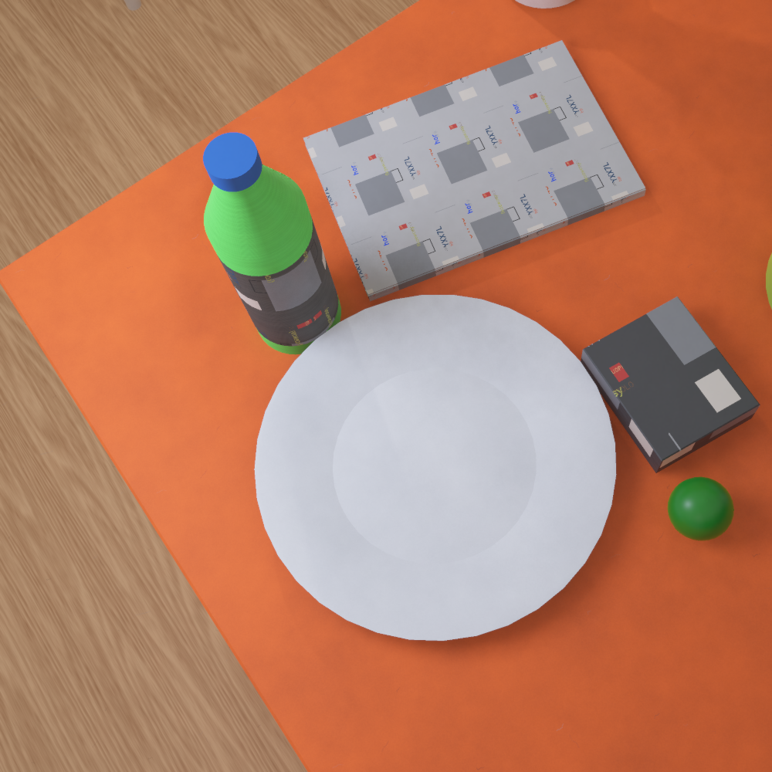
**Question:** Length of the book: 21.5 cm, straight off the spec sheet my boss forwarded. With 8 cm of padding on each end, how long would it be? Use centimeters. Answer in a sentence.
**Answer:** That would be 37.5 cm.

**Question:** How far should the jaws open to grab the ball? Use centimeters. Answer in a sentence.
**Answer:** The physical width of the ball comes out to 3.9 cm.

